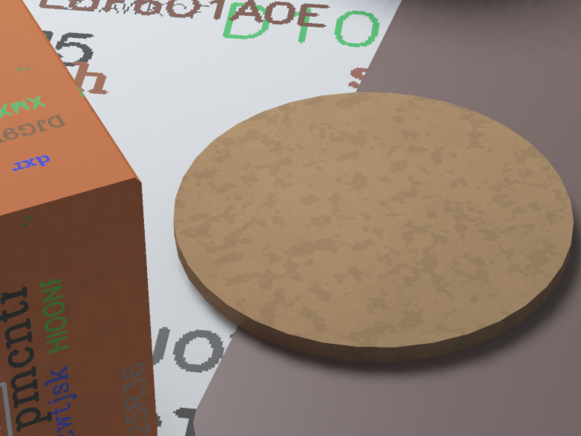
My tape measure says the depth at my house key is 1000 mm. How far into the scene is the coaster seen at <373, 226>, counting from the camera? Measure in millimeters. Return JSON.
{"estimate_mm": 439}

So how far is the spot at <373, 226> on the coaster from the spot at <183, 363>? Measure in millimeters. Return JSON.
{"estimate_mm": 54}

